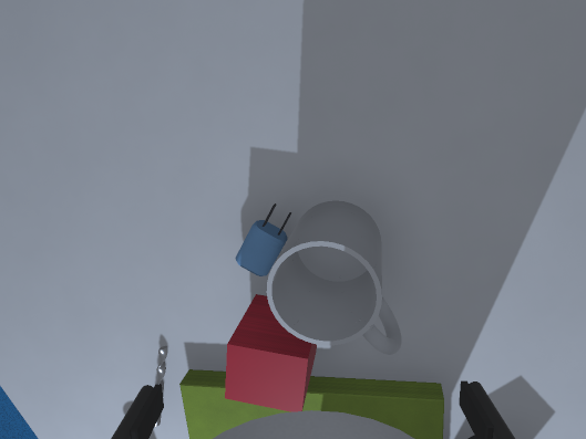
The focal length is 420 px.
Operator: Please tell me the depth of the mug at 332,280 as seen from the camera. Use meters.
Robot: 0.32 m.
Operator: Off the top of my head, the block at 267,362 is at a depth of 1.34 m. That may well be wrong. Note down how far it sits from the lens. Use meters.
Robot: 0.28 m.
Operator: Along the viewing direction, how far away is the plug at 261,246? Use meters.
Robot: 0.3 m.
